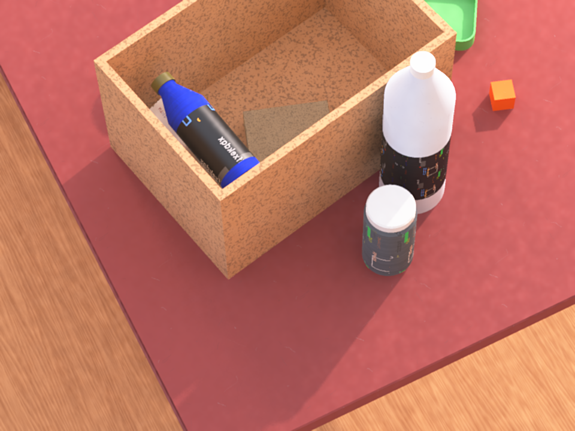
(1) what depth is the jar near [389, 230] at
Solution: 237 cm.
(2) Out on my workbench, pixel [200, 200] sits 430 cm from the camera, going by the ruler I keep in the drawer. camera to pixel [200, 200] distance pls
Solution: 430 cm.
